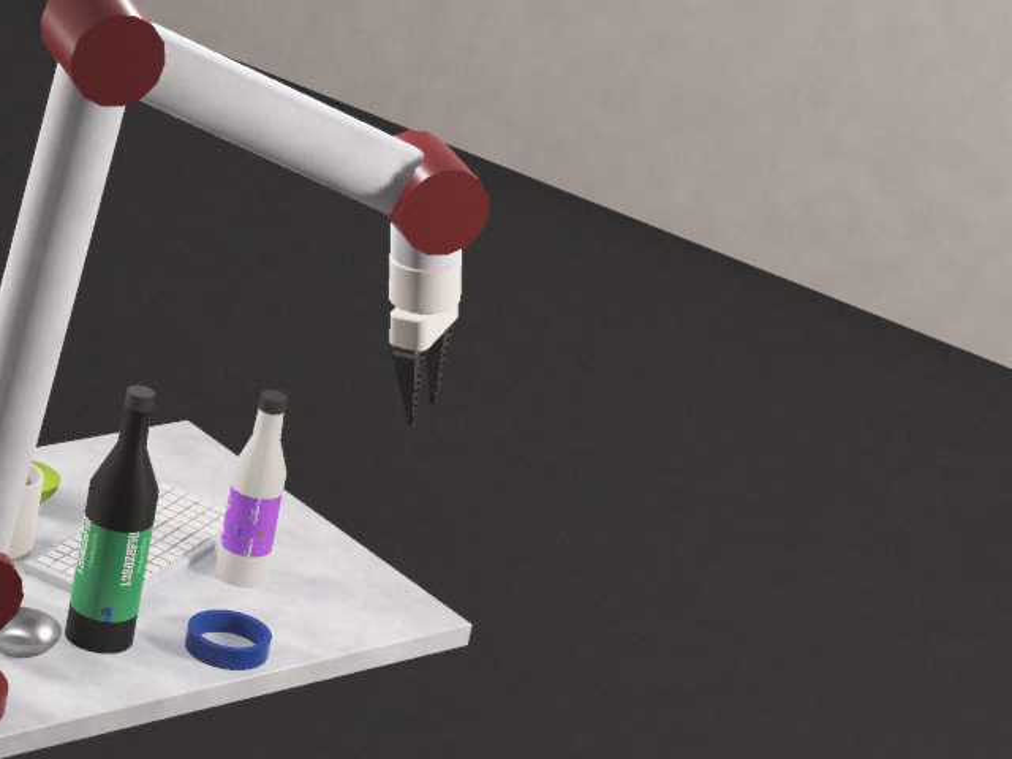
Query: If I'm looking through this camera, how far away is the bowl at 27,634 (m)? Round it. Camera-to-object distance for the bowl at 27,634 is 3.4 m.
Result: 3.4 m
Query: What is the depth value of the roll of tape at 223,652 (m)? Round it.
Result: approx. 3.4 m
